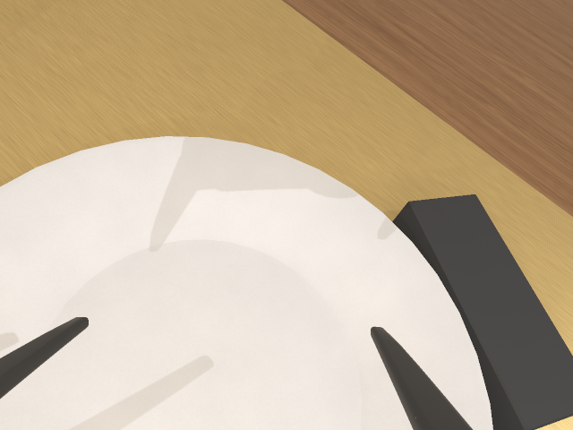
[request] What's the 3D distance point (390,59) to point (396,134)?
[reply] about 1725 millimetres
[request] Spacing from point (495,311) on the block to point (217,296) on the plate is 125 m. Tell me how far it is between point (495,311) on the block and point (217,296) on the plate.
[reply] I think there's been a mix-up: it looks like 125 millimetres, not 125 m.
